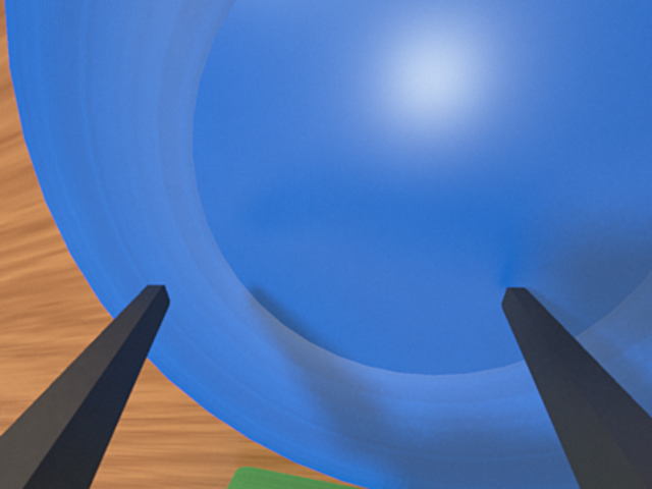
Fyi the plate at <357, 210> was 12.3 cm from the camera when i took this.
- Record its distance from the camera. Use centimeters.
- 12.3 cm
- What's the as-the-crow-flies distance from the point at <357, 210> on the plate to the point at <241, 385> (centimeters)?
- 9.4 cm
